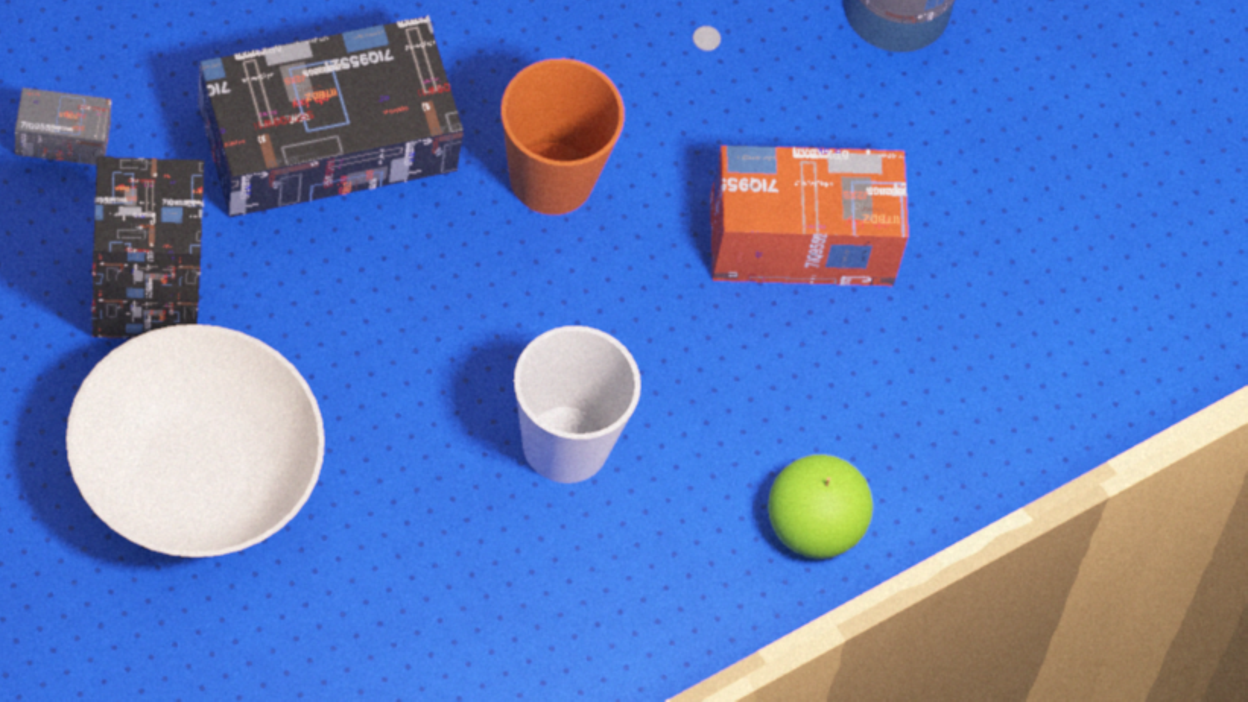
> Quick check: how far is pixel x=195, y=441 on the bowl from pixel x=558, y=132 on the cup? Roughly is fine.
34 cm.
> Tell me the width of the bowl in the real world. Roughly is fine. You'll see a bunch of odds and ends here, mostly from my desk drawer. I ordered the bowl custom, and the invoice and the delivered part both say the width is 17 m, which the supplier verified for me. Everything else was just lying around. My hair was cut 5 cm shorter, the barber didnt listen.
About 17 cm, going by the photo. Is 17 m a typo?
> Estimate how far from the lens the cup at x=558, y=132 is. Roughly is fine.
369 cm.
